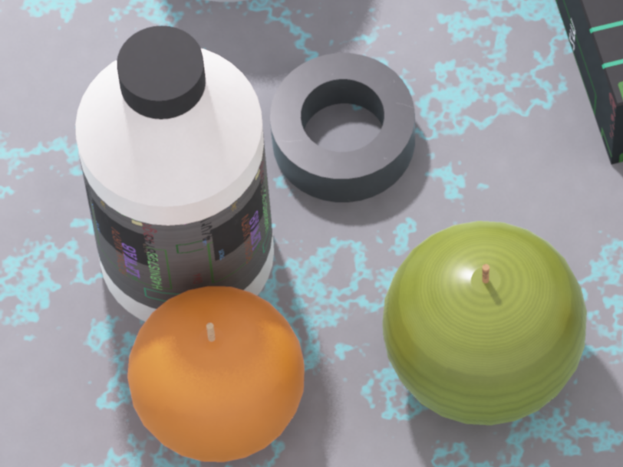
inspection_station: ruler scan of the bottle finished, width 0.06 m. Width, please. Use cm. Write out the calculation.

Real size ~ 6.0 cm (your figure)
So the width is 6.0 cm.
